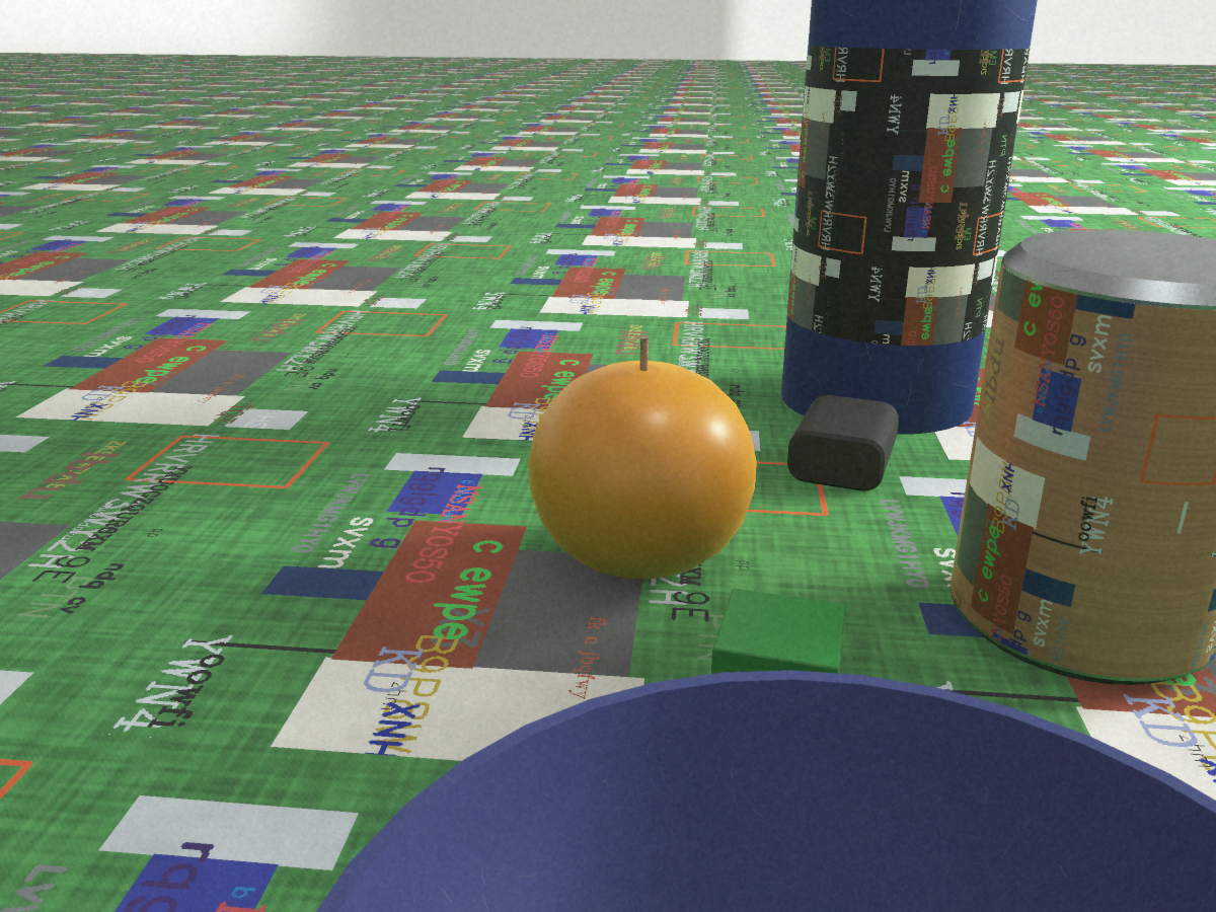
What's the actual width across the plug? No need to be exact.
0.04 m
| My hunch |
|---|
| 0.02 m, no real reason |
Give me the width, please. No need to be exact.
0.04 m
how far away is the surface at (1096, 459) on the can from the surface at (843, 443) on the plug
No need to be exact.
0.13 m
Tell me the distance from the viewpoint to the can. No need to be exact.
0.25 m
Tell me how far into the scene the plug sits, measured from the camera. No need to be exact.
0.38 m
